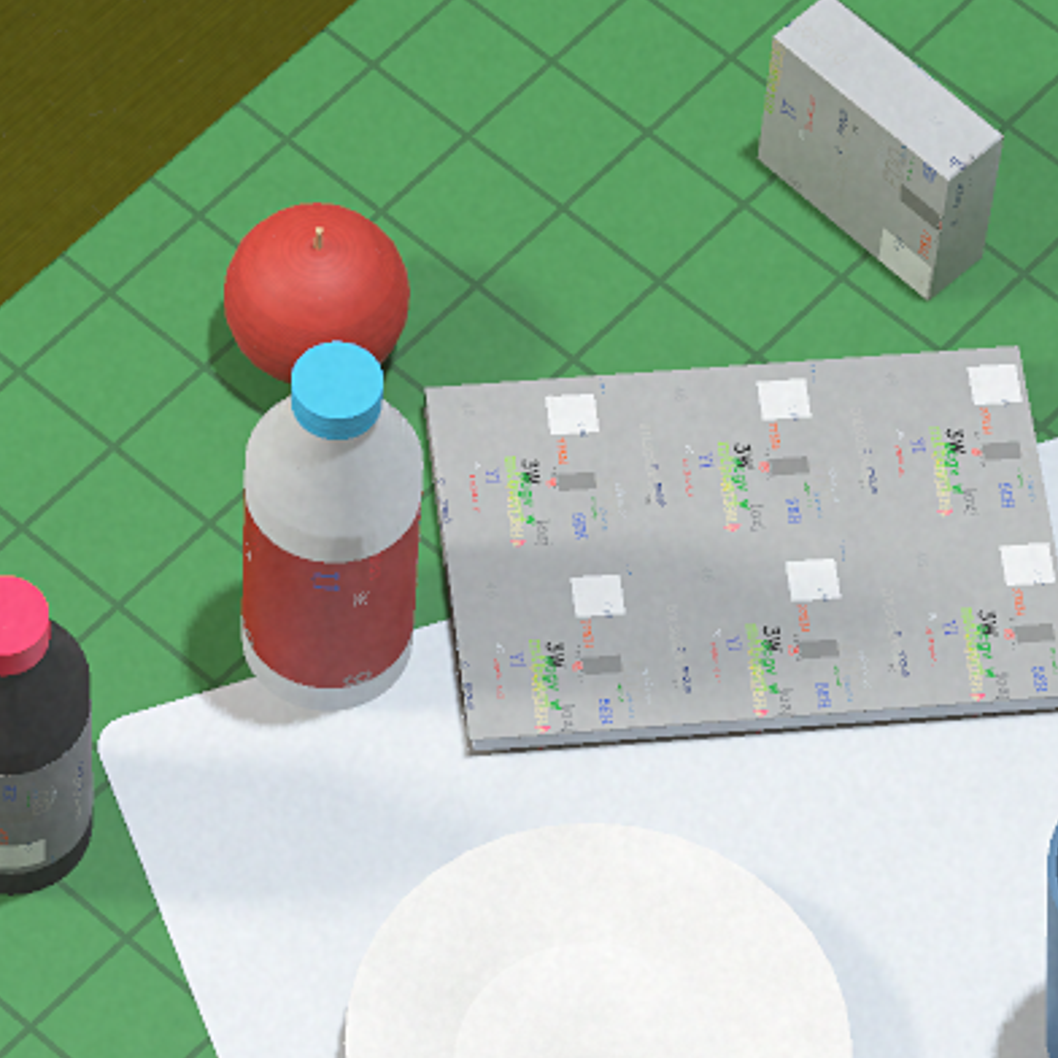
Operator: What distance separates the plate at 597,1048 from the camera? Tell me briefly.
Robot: The z-distance from the camera to the plate at 597,1048 is 7.4 feet.
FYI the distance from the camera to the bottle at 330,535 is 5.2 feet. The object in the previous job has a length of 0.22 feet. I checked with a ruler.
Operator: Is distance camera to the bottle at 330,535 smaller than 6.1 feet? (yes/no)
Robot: yes
